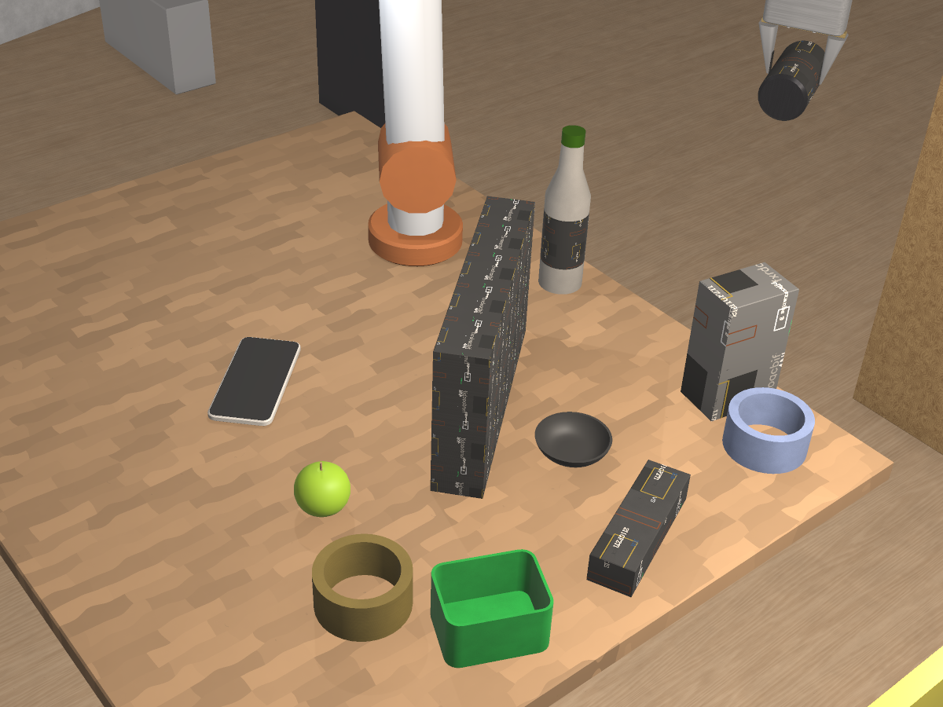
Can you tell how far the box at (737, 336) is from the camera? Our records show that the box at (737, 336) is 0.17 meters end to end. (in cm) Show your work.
Real span = 17.0 cm, as given
Endpoints: (726, 416), (752, 265)
Span in the image = sqrt((752 - 726)^2 + (416 - 265)^2) = 153 px
Focal length: about 1270 px
Depth = focal length * real span / span in the image = 1270 * 17.0 / 153 = 141.1 cm
